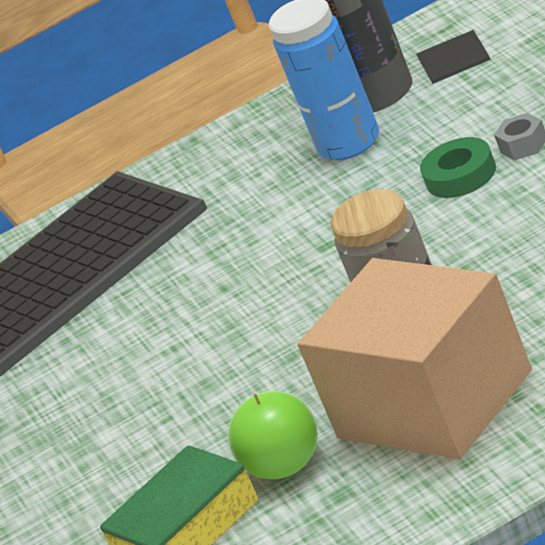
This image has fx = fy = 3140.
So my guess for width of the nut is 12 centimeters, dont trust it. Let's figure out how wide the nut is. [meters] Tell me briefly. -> 0.04 metres or so.
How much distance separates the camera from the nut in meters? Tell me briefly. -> I'd say 2.77 metres.
